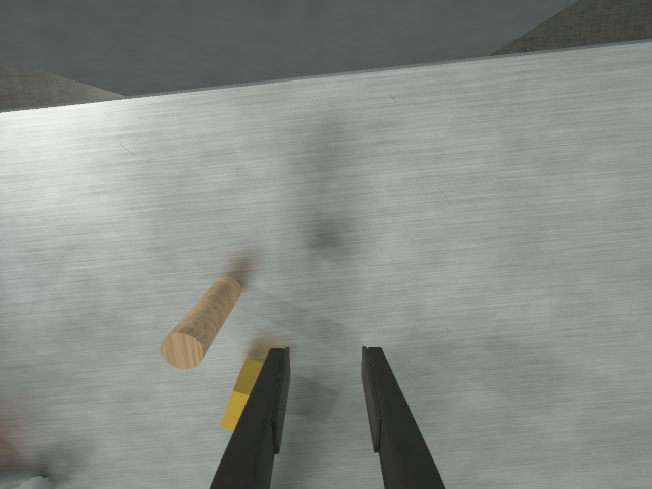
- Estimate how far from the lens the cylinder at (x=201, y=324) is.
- 14.4 centimetres
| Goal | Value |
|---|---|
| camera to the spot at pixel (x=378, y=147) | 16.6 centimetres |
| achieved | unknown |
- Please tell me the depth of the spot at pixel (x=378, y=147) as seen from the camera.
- 17.2 centimetres
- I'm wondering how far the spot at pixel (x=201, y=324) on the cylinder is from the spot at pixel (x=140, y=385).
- 13.1 centimetres
